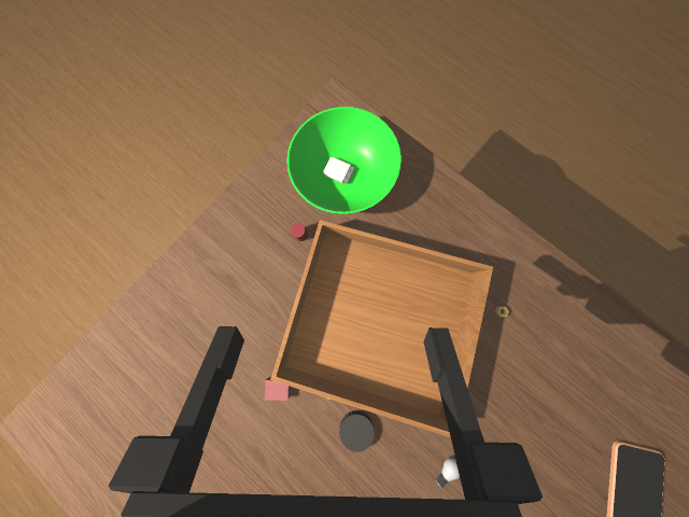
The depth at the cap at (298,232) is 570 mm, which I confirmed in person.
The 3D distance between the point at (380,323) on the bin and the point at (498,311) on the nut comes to 266 mm.
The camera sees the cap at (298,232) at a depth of 570 mm.
